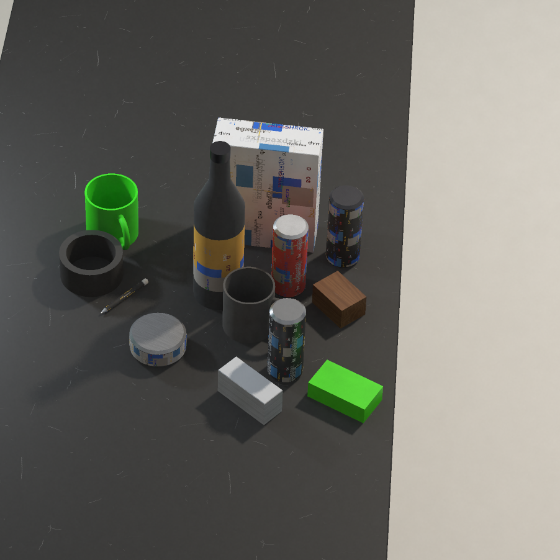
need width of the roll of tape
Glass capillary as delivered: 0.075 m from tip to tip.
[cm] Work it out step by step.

Distance from the camera ≈ 366.7 cm
Endpoints: (60, 264), (122, 262)
Apparent size = √((122 - 60)² + (264 - 262)²) = 62 px
Focal length ≈ 2410 px
Actual size = distance from the camera × apparent size / focal length = 366.7 × 62 / 2410 = 9.4 cm
